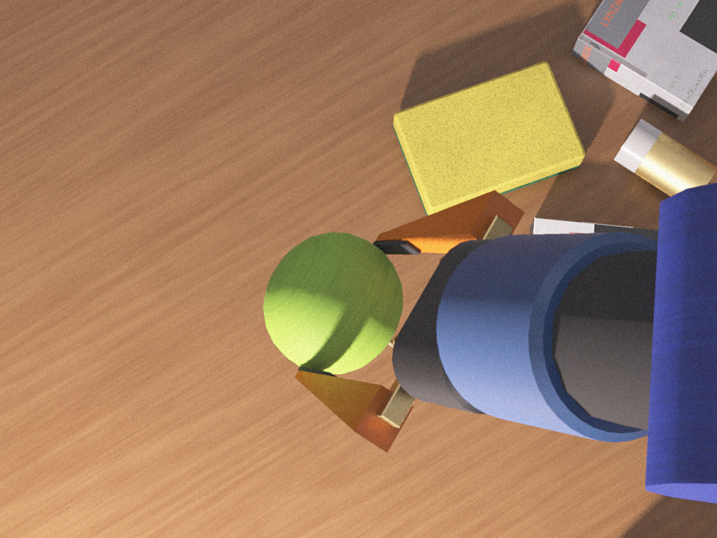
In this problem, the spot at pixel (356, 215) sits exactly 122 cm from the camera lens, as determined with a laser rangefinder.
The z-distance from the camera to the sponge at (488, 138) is 120 cm.
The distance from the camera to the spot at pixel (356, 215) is 122 cm.
